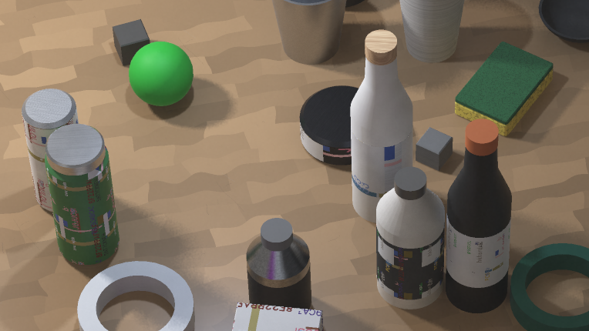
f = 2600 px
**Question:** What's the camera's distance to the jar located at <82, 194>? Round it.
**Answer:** Approximately 247 centimetres.

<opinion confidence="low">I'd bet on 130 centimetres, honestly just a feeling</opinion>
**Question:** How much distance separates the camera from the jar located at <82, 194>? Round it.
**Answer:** I'd estimate 247 centimetres.

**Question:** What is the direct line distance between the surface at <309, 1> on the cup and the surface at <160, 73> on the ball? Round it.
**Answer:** 20 centimetres

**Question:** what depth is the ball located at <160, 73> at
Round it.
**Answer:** 264 centimetres or so.

